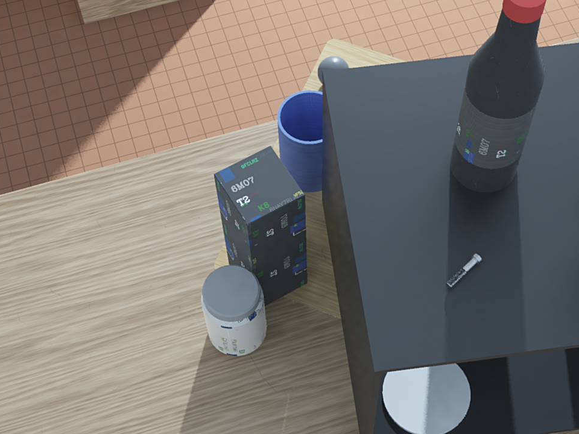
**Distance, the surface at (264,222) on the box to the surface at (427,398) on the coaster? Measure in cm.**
26.3 cm

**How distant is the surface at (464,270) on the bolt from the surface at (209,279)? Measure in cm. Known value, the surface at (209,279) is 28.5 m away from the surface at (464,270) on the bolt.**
28.5 m can't be right. It looks like about 28.5 cm.

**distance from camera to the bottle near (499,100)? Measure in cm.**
81.3 cm

